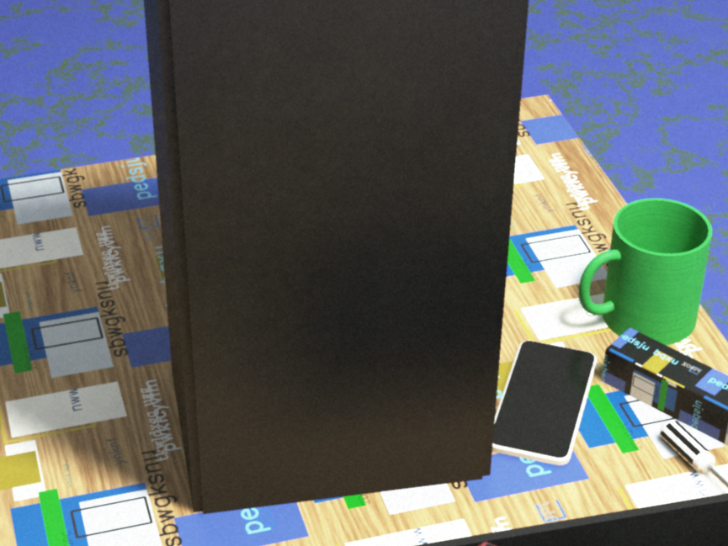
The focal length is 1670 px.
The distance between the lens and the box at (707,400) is 145 cm.
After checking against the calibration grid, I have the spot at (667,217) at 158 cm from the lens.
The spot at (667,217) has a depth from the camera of 158 cm.
